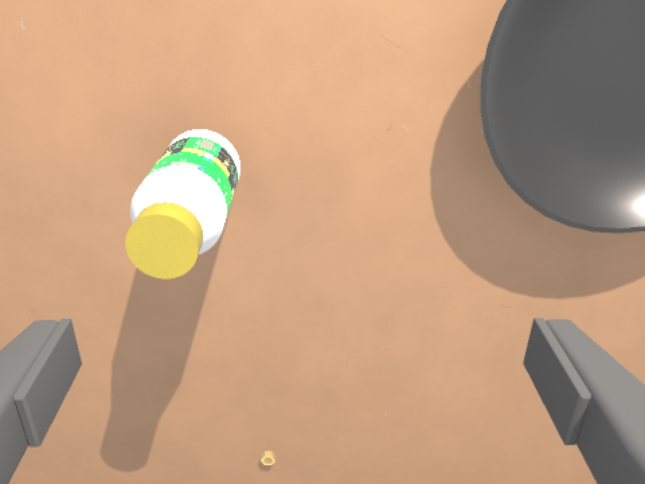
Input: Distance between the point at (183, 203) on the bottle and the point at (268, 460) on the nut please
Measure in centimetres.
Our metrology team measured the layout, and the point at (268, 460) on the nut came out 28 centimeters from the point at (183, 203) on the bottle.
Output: Straight line: 28 centimeters.
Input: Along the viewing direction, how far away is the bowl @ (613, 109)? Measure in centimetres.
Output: The camera is 33.4 centimeters from the bowl @ (613, 109).
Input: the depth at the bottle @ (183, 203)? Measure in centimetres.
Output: It's 26.1 centimeters away.
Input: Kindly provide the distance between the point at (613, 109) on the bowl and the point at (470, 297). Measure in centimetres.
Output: I get 14.6 centimeters.
